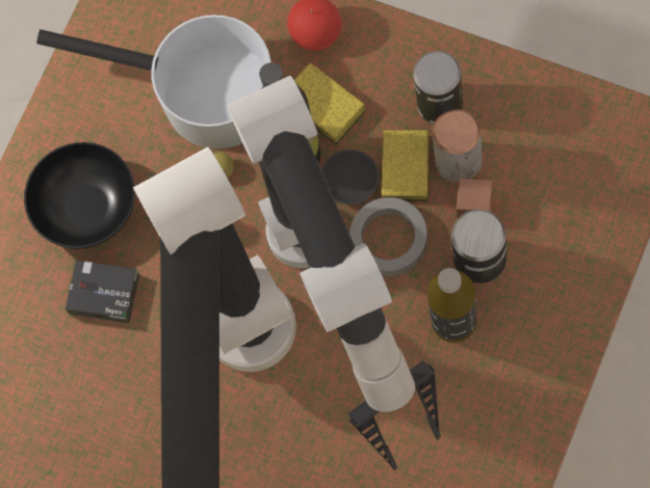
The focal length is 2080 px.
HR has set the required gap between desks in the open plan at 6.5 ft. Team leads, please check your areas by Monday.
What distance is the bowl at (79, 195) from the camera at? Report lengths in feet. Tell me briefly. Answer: Estimated at 9.8 ft.
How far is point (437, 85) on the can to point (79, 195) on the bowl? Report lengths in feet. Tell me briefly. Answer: Somewhere around 1.8 ft.
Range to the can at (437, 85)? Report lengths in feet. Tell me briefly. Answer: That's 9.4 ft.
